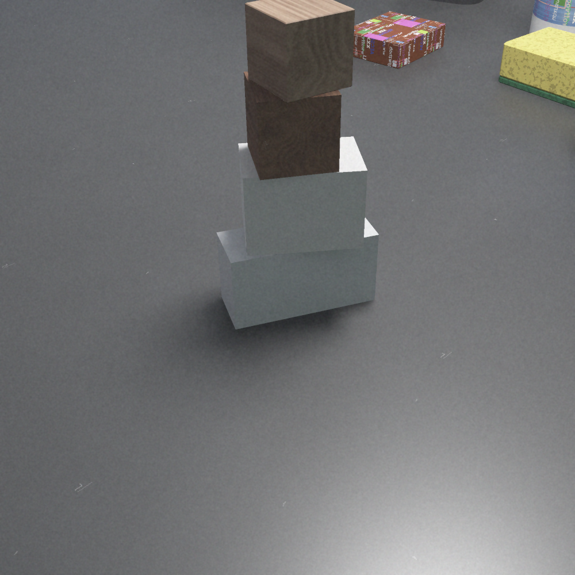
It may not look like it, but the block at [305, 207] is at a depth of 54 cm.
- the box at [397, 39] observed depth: 103 cm.
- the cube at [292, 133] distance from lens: 50 cm.
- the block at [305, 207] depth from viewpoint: 54 cm.
